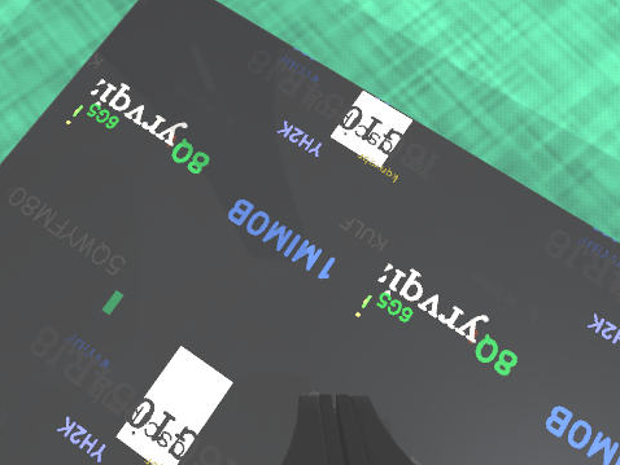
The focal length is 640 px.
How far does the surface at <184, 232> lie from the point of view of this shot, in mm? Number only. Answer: 145
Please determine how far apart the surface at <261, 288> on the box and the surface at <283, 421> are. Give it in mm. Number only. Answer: 29
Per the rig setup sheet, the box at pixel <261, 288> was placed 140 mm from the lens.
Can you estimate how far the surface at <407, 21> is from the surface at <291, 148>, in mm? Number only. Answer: 76
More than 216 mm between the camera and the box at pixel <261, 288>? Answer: no
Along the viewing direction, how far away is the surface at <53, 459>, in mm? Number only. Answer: 130
